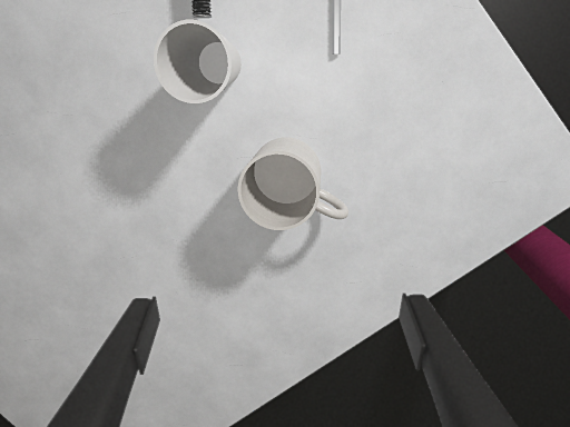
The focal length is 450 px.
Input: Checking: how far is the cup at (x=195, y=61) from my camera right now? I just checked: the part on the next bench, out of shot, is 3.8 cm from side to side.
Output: Around 46.3 cm
